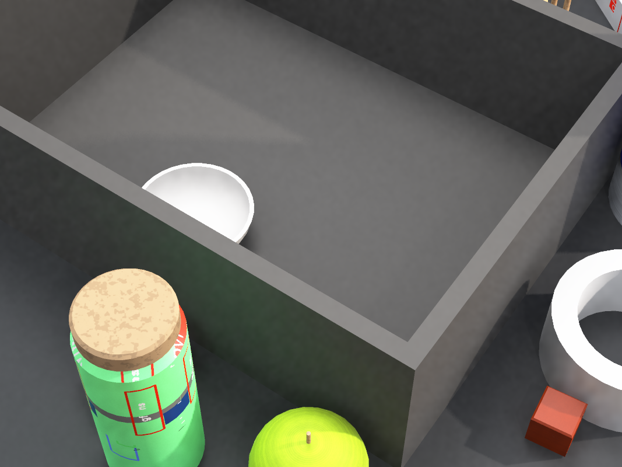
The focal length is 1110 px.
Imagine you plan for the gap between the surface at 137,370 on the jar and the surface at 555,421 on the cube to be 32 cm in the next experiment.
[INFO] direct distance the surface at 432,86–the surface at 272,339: 29.9 cm
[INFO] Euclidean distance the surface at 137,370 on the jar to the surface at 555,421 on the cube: 26.2 cm
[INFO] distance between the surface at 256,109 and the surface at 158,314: 32.9 cm
